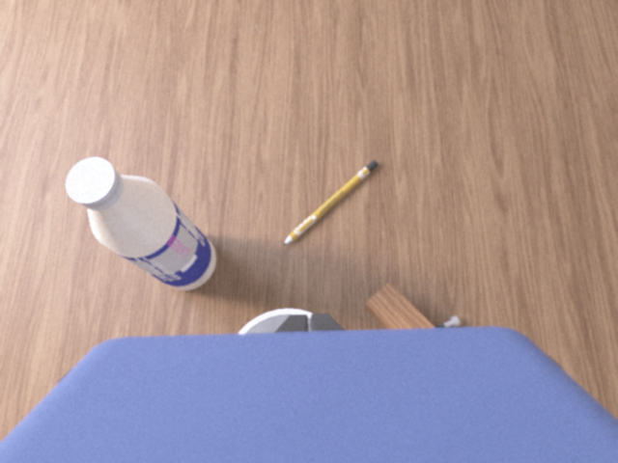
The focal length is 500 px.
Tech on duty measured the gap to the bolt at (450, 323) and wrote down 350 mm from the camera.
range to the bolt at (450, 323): 350 mm
